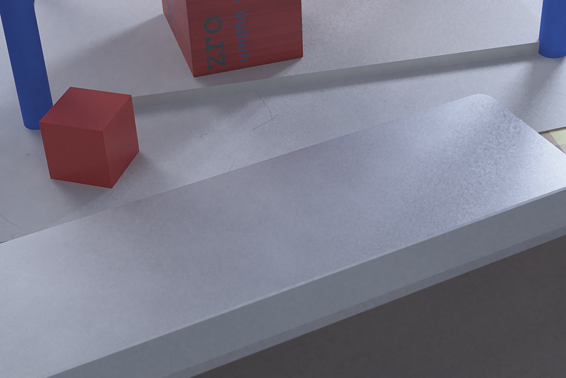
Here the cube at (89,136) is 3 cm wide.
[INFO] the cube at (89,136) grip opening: 3 cm.
